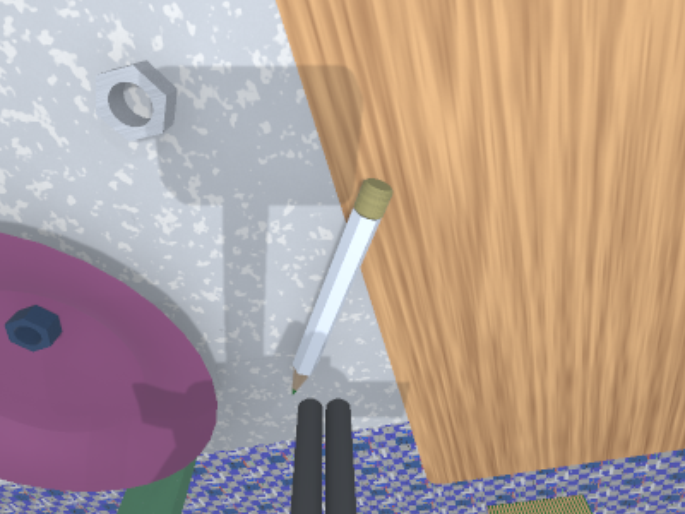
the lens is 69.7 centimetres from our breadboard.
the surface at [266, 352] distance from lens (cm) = 18.1
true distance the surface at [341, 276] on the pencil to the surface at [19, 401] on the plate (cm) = 17.4
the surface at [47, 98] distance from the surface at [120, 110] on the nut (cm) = 2.6
